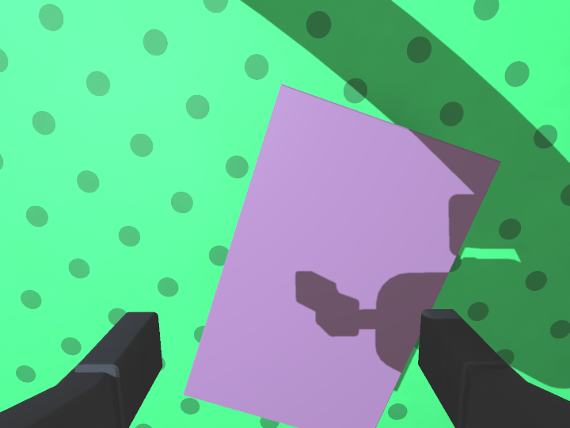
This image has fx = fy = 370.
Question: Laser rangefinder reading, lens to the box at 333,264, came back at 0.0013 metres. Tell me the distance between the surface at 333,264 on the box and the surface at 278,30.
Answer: about 0.17 metres

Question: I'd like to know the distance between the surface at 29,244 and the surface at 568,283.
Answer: about 0.45 metres

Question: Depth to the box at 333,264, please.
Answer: I think there's been a mix-up: it looks like 0.2 metres, not 0.0013 metres.

